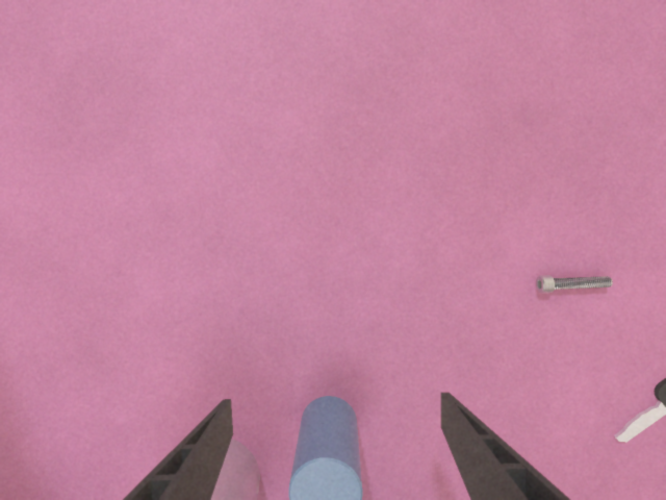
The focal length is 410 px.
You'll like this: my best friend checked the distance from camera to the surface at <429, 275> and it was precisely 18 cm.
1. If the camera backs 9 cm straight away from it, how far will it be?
That would be 27 cm.
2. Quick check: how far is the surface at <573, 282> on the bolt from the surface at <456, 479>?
I get 10 cm.
